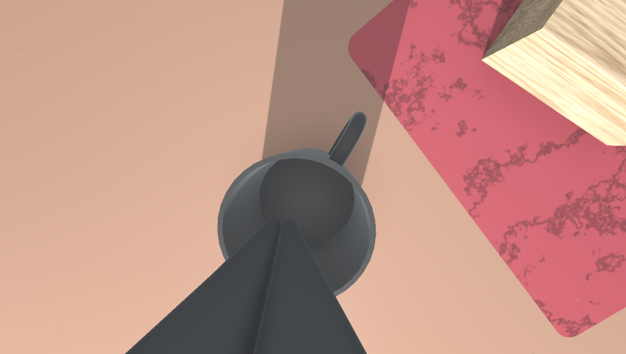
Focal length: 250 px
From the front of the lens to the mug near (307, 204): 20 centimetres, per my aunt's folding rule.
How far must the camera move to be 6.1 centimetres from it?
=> 13.9 centimetres
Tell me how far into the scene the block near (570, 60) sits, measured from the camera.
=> Roughly 13.8 centimetres
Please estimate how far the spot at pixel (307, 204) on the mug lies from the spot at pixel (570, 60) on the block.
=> Roughly 18 centimetres
